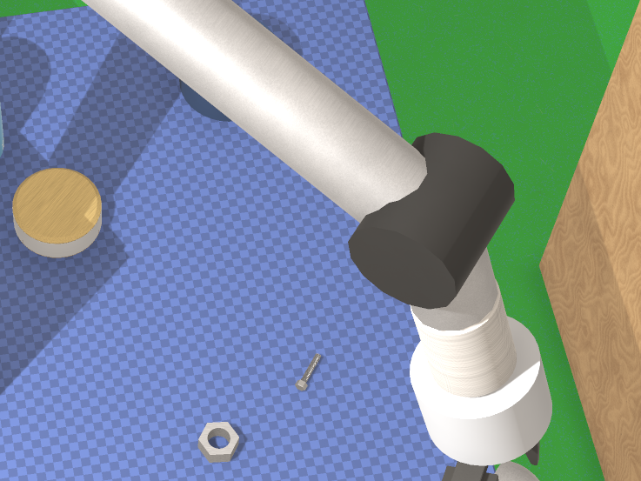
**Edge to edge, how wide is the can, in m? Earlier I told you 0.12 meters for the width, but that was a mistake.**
0.08

